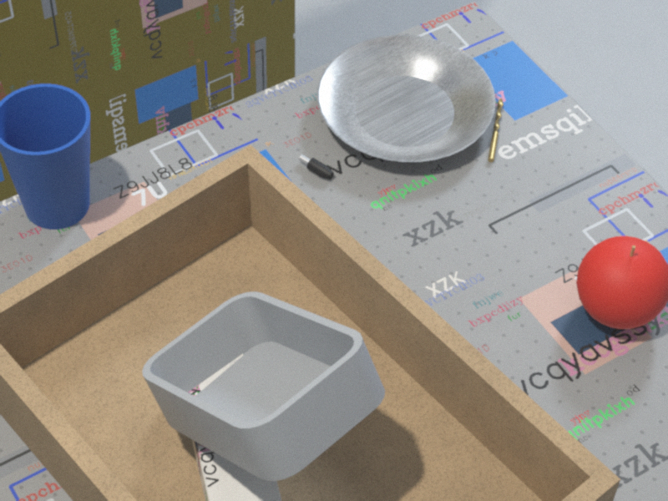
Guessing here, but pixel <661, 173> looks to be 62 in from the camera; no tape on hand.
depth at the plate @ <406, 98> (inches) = 50
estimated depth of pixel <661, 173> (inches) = 86
